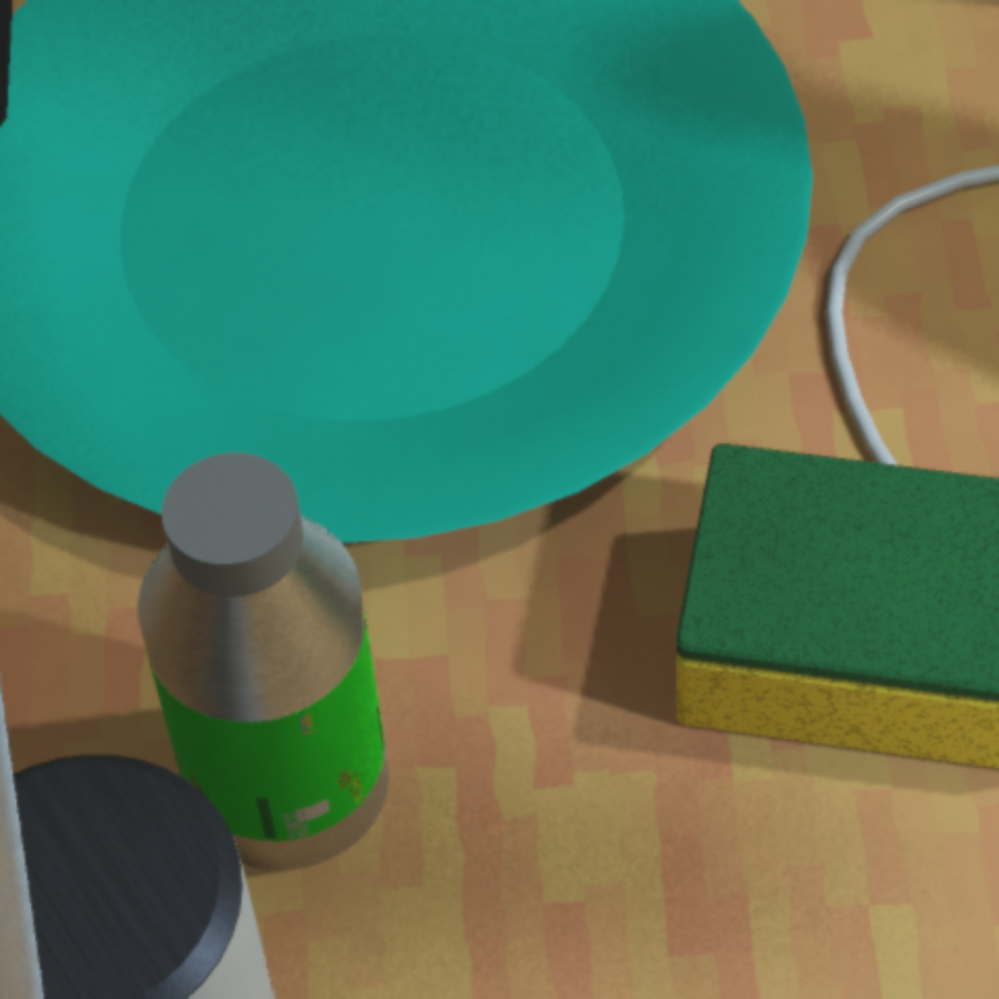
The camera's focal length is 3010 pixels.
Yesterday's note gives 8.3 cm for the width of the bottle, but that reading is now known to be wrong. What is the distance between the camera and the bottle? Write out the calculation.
Physical span ≈ 5.0 cm
Edge pixels: (157, 686), (367, 634)
Apparent span = √((367 − 157)² + (686 − 634)²) = 216 px
Distance from the camera = focal length × physical span / apparent span = 3010 × 5.0 / 216 = 69.7 cm
